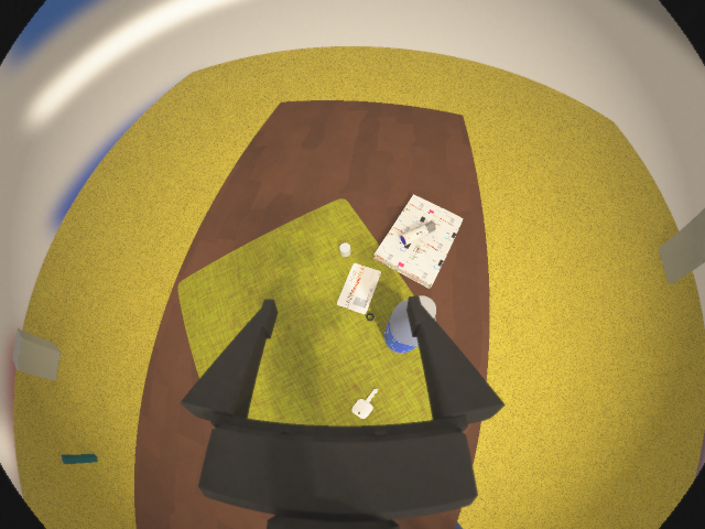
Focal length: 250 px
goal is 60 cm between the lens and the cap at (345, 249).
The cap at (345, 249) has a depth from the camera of 46 cm.
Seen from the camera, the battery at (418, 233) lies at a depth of 44.8 cm.
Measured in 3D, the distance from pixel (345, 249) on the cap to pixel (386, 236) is 8.2 cm.
